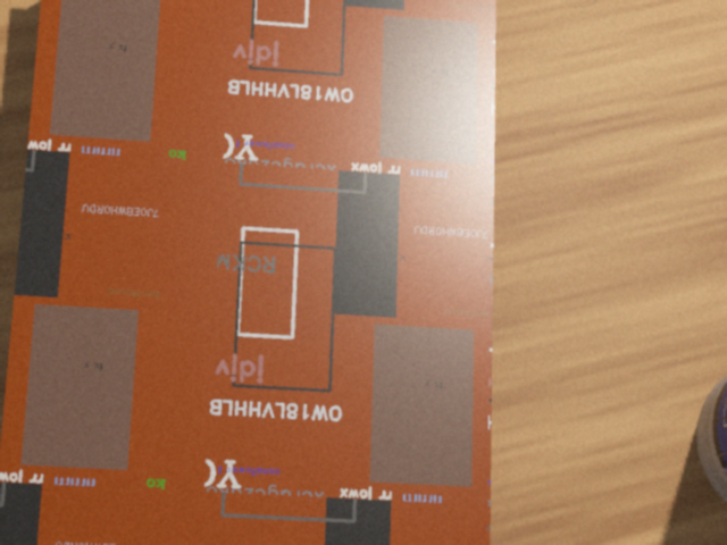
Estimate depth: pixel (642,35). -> Measured from the camera, pixel (642,35) is 52.1cm away.
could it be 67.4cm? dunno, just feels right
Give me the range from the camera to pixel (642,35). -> Along the camera's viewing axis, pixel (642,35) is 52.1cm out.
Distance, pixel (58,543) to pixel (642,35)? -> In the real scene, pixel (58,543) and pixel (642,35) are separated by 23.7cm, point to point.
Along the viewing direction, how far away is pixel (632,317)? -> Pixel (632,317) has a depth from the camera of 49.6cm.
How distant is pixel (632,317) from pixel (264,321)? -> Between pixel (264,321) and pixel (632,317), the distance is 11.5cm.
